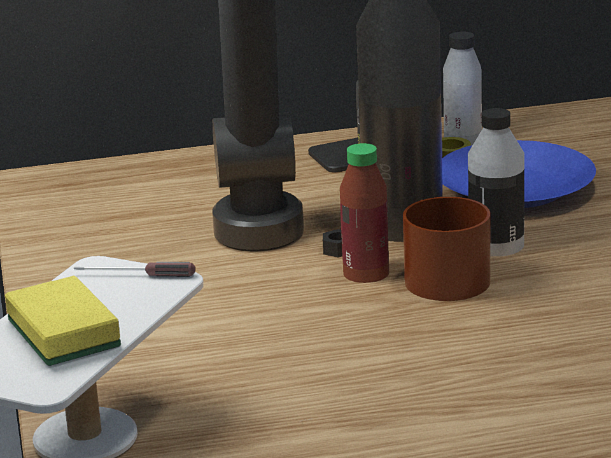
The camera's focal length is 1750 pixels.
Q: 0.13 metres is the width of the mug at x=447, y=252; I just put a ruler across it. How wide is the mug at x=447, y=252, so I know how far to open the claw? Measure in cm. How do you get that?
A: Physical span = 13.0 cm (given)
No estimate is needed, so the answer is 13.0 cm.
